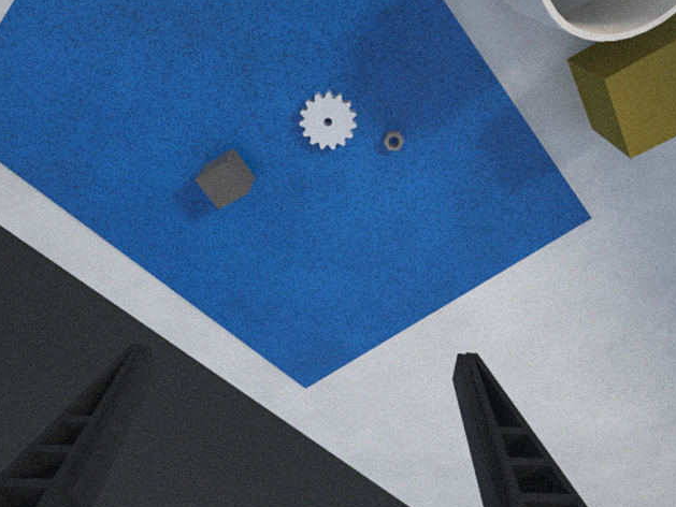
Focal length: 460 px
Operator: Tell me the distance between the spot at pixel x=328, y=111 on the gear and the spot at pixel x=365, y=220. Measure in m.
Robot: approx. 0.1m
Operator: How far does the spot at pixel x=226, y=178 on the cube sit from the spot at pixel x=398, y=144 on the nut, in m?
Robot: approx. 0.13m
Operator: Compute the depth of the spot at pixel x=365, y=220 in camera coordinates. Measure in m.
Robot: approx. 0.38m
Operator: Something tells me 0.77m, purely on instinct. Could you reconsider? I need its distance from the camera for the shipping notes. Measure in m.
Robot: approx. 0.38m
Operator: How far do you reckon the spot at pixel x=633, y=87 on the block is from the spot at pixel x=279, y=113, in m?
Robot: approx. 0.23m
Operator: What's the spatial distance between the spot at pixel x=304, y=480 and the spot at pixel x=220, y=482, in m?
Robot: approx. 0.43m
